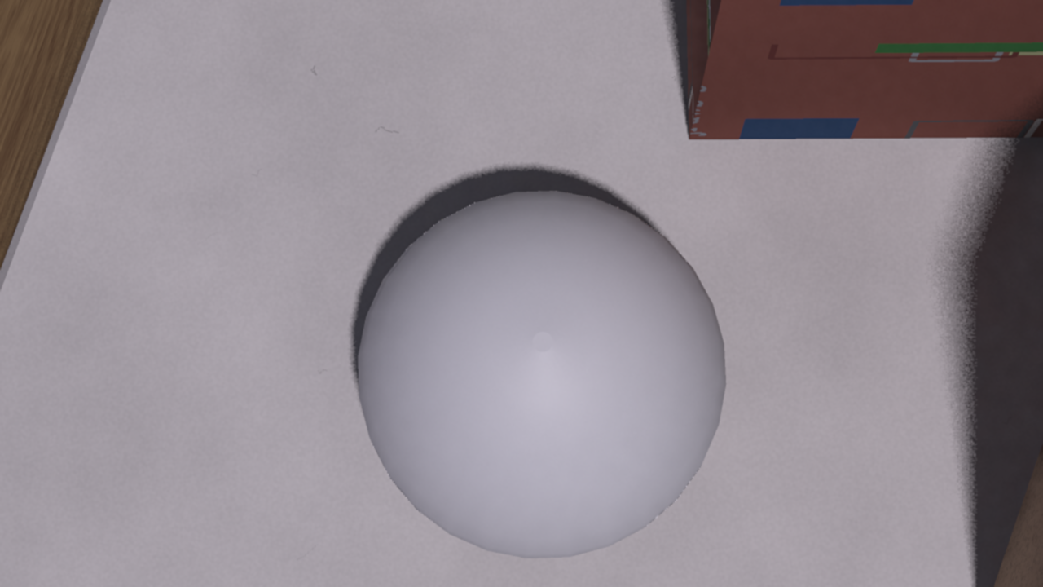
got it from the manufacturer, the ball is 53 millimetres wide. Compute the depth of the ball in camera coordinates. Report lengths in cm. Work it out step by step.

Physical span ≈ 5.3 cm (your figure)
Edge pixels: (373, 302), (709, 446)
Span in the image = √((709 - 373)² + (446 - 302)²) = 366 px
Focal length ≈ 2780 px
Distance from the camera = focal length · physical span / span in the image = 2780 · 5.3 / 366 = 40.3 cm
